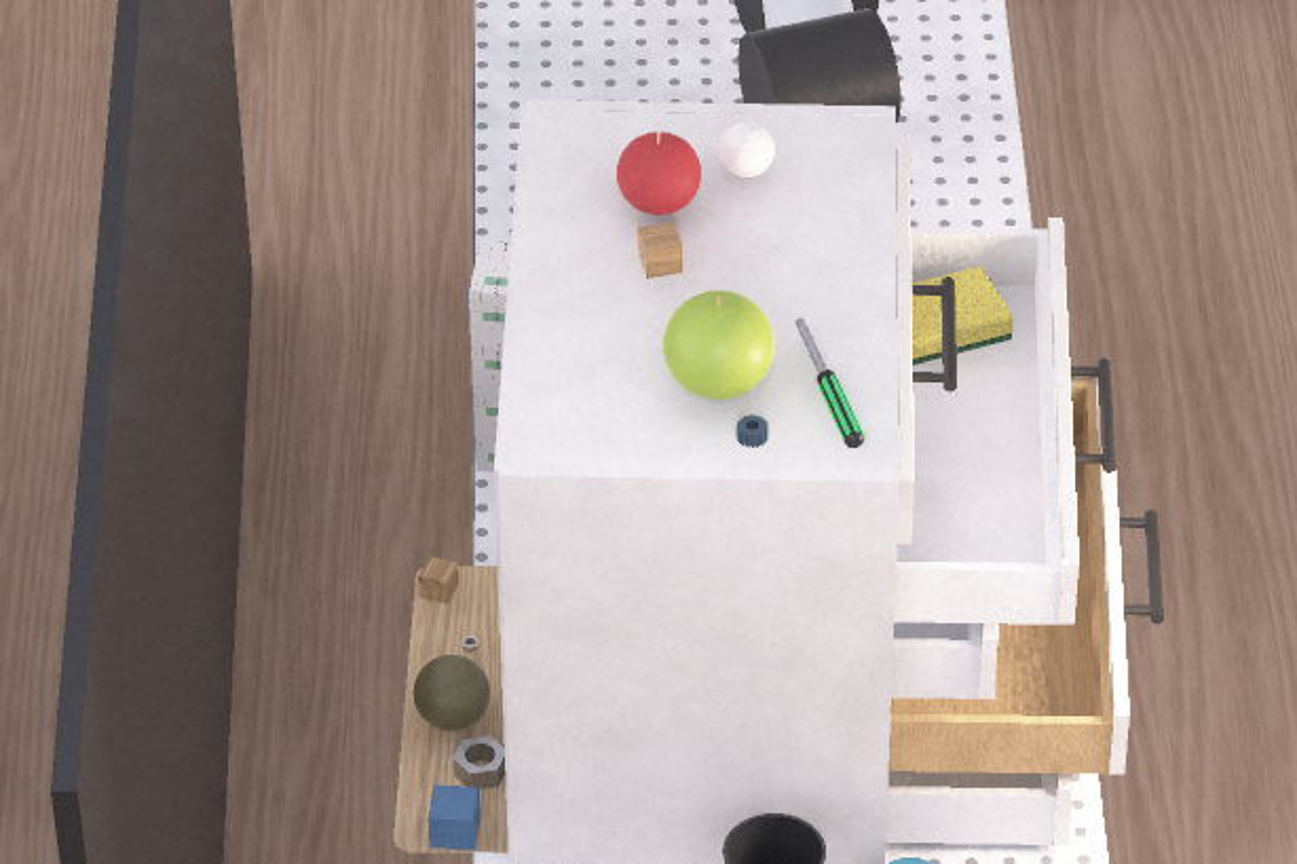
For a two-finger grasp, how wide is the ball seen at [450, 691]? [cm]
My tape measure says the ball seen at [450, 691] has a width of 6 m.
That 6 m doesn't fit this picture. I'd estimate 6 cm.
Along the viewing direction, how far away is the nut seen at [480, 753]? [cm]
about 408 cm
